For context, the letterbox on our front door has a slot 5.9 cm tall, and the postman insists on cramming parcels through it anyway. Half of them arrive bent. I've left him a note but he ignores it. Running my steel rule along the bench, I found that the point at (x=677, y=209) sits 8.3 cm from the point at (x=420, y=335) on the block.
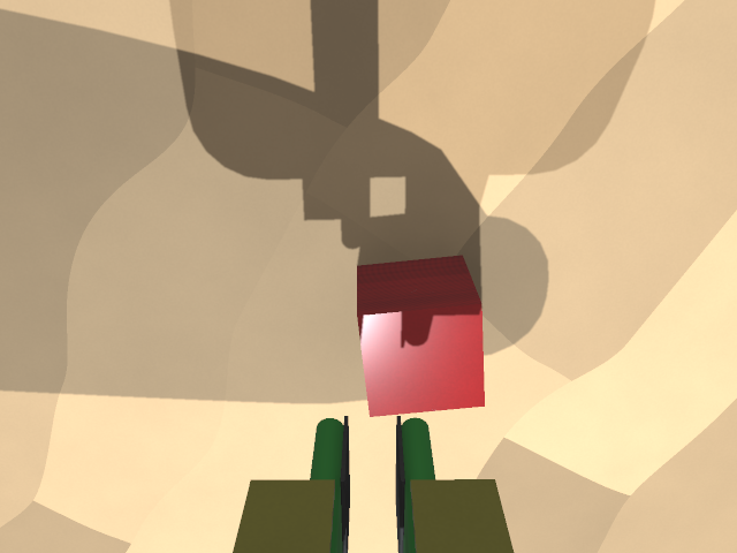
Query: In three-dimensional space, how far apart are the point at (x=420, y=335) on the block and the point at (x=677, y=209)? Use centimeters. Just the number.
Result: 8.3
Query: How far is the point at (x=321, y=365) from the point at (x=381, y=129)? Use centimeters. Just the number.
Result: 7.5
